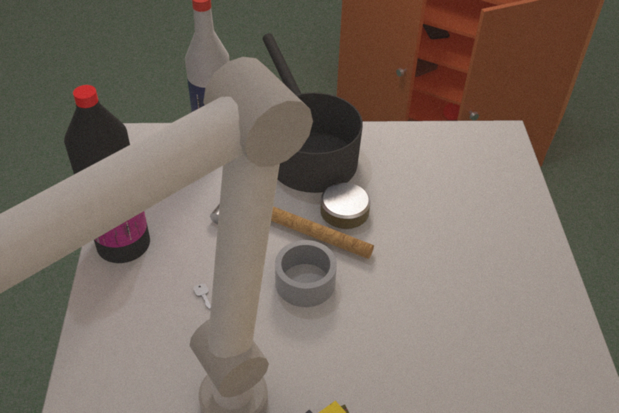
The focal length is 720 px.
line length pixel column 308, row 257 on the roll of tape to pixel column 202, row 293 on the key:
18 cm
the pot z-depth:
137 cm
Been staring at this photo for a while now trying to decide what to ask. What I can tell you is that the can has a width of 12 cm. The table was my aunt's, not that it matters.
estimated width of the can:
12 cm
